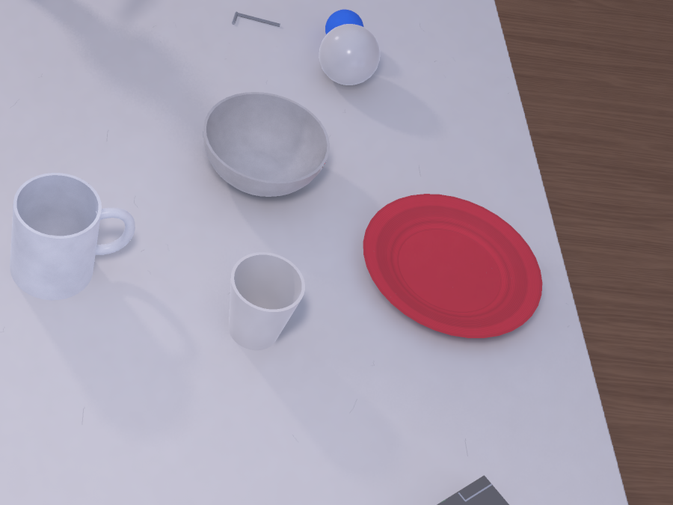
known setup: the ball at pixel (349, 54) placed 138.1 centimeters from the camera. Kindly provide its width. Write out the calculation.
Distance from the camera ≈ 138.1 cm (given)
Edges: (319, 54), (379, 54)
Apparent size = 379 − 319 = 60 px
Focal length ≈ 1180 px
Actual size = distance from the camera × apparent size / focal length = 138.1 × 60 / 1180 = 7.0 cm
